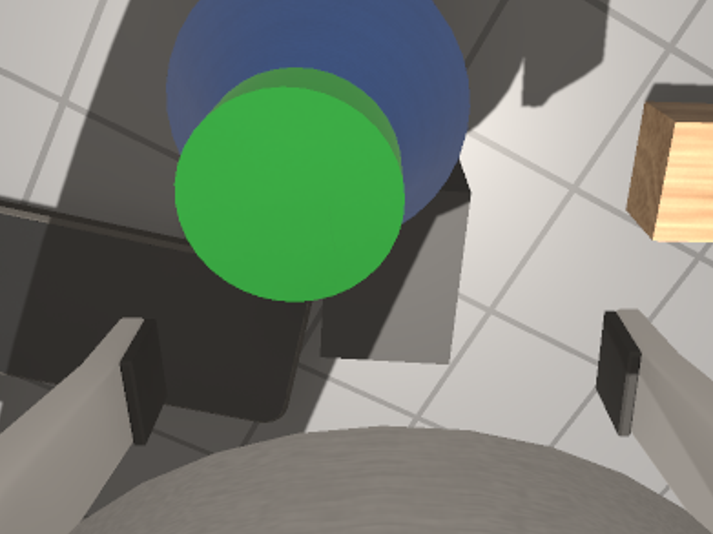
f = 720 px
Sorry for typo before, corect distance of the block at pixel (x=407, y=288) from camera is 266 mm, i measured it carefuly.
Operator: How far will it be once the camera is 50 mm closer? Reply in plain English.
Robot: That comes to 216 mm.
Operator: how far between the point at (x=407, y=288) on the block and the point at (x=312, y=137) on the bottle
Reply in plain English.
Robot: It comes to 170 mm.
